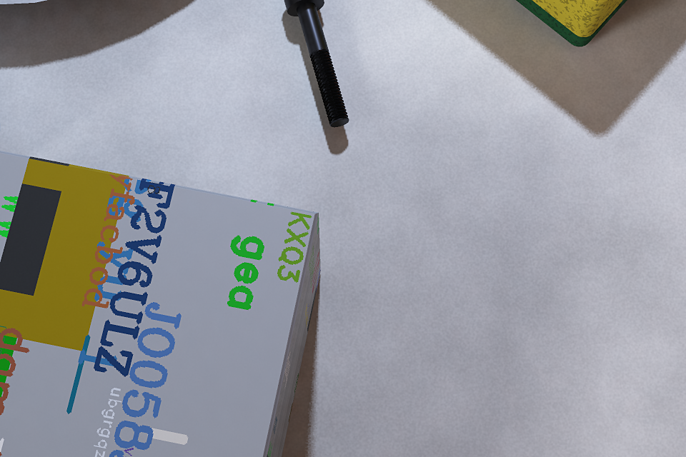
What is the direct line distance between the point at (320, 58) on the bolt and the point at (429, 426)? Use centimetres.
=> Estimated: 11.1 cm.
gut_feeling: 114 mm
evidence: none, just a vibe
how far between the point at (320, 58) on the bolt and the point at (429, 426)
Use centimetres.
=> Approximately 11.1 cm.
